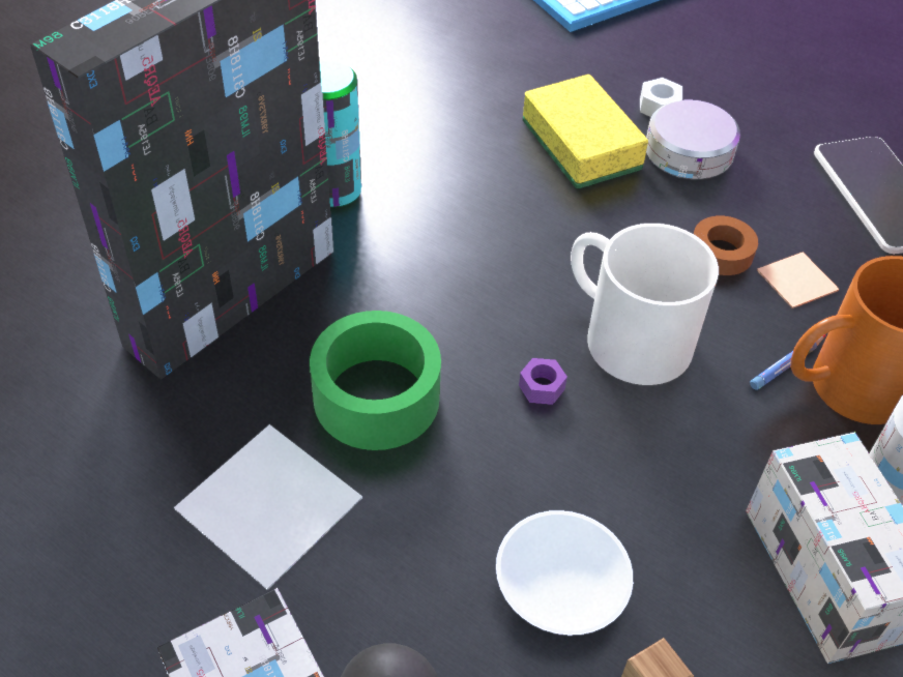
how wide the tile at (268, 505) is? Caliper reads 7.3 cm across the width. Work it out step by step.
Actual size = 7.3 cm (your figure)
No estimate is needed, so the answer is 7.3 cm.
